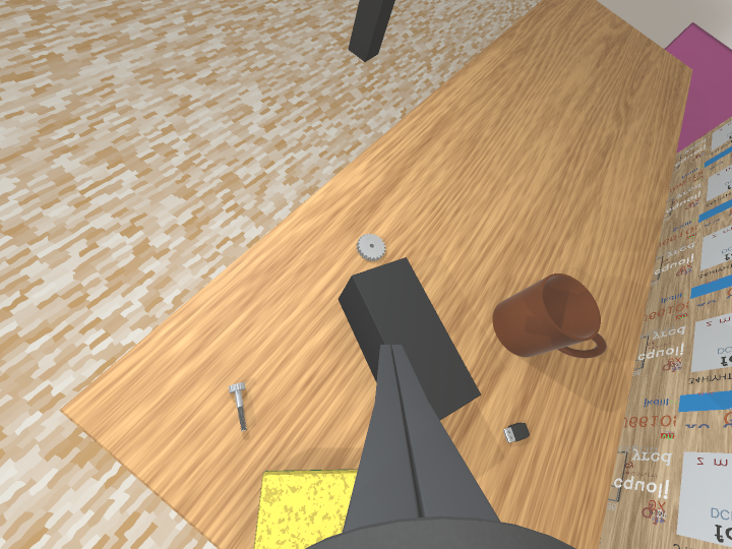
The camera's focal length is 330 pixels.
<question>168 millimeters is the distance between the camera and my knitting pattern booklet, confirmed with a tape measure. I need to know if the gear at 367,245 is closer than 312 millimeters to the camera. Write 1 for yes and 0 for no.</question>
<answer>0</answer>
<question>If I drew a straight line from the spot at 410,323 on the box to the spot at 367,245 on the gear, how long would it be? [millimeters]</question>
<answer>Around 137 millimeters</answer>
